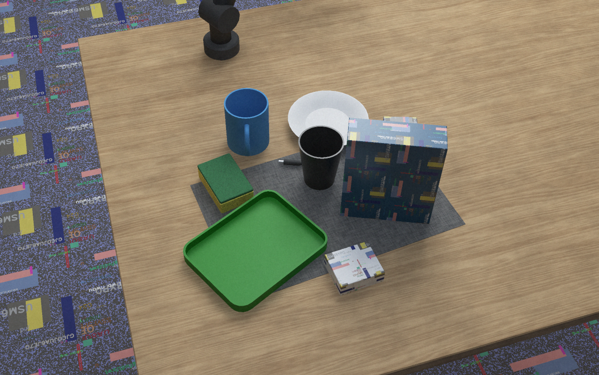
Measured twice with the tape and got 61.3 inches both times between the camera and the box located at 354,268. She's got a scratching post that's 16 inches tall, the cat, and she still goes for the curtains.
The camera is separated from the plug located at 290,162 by 70.3 inches.
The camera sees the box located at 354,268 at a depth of 61.3 inches.
